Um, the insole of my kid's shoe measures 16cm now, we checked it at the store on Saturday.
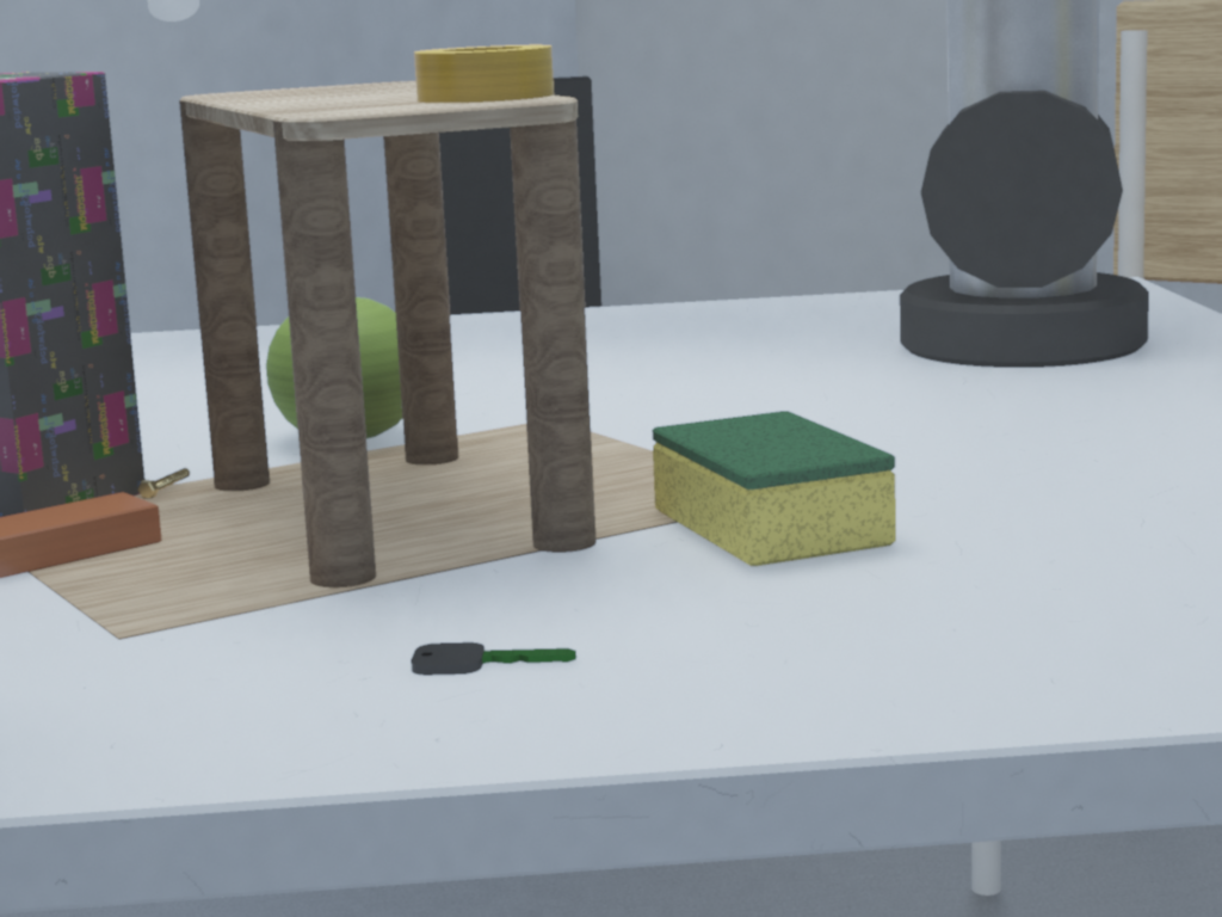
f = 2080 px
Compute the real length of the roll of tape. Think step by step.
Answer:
Distance ≈ 80.8 cm
Endpoints: (415, 77), (552, 71)
Apparent span = √((552 − 415)² + (77 − 71)²) = 137 px
Physical span = distance × apparent span / focal length = 80.8 × 137 / 2080 = 5.3 cm
